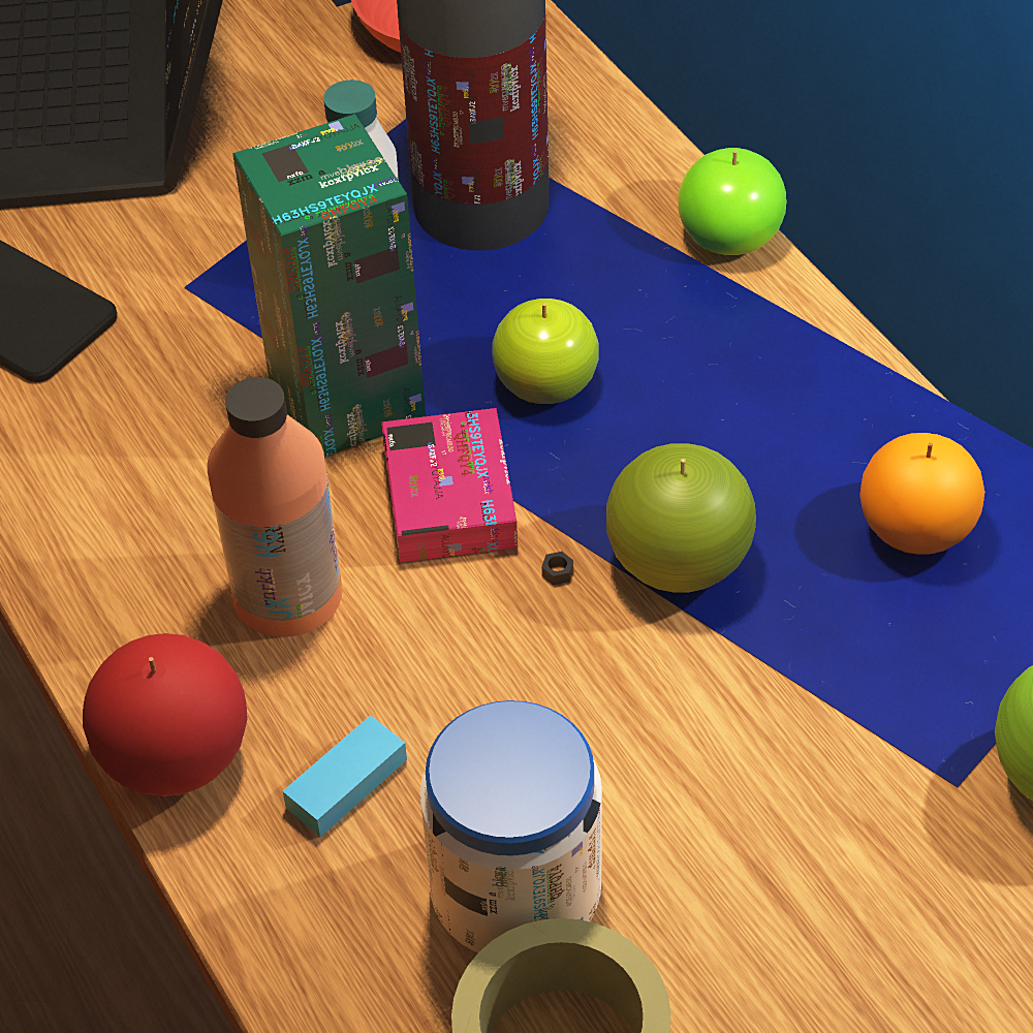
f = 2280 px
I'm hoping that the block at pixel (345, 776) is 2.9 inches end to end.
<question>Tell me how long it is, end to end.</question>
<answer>2.6 inches</answer>
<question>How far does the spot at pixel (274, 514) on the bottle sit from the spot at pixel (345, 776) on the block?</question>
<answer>5.5 inches</answer>
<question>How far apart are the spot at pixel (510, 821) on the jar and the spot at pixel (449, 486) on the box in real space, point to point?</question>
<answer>11.5 inches</answer>
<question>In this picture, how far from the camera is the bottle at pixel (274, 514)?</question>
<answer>46.4 inches</answer>
